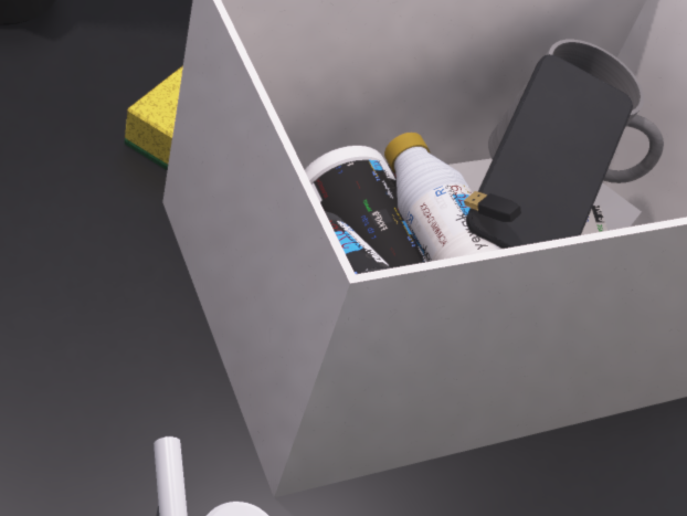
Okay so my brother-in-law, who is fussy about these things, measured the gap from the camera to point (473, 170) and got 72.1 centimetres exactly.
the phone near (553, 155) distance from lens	56.5 centimetres.
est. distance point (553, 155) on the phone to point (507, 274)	12.7 centimetres.
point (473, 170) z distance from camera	72.1 centimetres.
